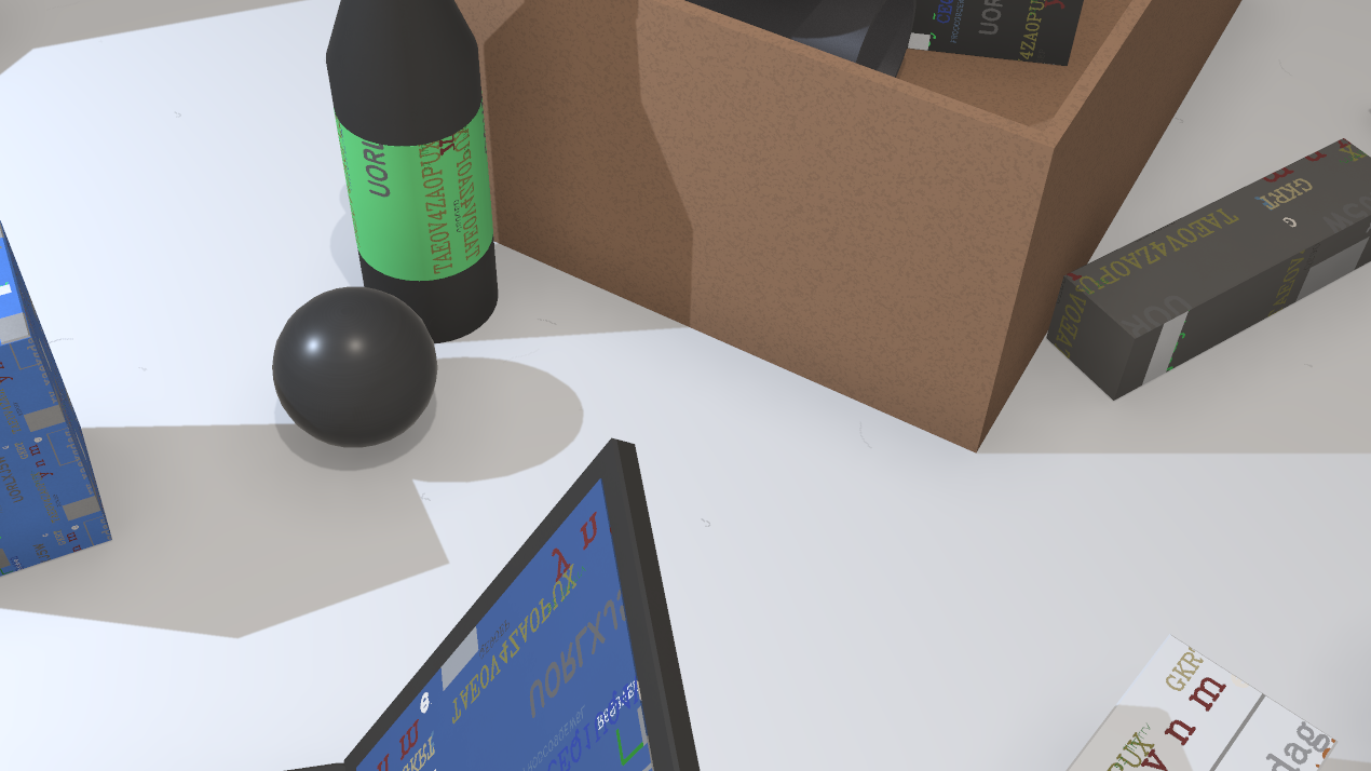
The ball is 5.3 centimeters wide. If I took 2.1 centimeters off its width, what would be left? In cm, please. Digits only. 3.2
